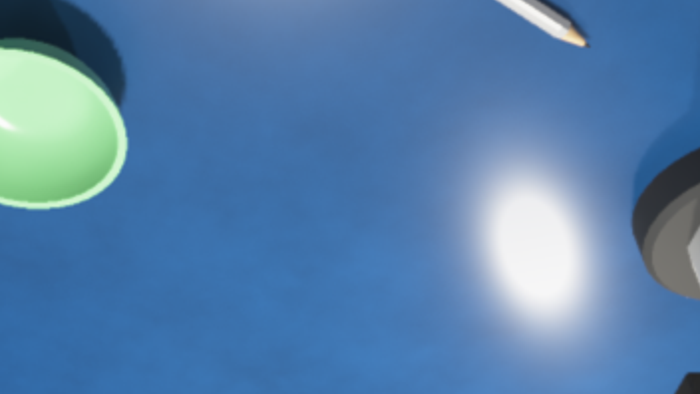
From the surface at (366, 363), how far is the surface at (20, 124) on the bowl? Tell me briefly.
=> Roughly 233 millimetres.
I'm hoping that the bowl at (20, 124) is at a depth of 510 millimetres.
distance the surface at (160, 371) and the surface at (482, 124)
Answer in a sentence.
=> It comes to 234 millimetres.
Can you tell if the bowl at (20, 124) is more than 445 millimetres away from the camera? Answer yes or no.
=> no
